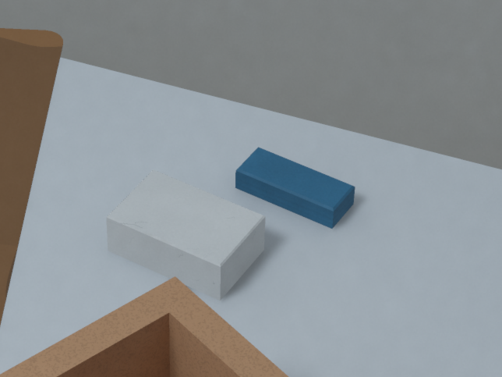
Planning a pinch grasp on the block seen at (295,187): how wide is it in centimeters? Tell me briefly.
2 cm

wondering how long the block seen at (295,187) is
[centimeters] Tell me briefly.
That's around 5 cm.

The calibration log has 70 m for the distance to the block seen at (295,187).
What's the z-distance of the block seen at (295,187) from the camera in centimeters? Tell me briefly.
Roughly 69.6 cm. The 70 m figure must have the wrong number or unit.

